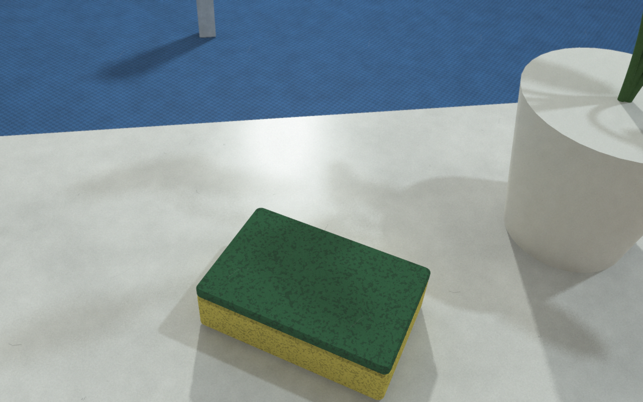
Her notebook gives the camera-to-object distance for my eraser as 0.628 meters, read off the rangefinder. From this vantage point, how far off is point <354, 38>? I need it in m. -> roughly 1.886 meters
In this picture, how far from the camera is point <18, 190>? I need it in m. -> roughly 0.397 meters
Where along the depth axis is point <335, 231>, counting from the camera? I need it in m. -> roughly 0.386 meters
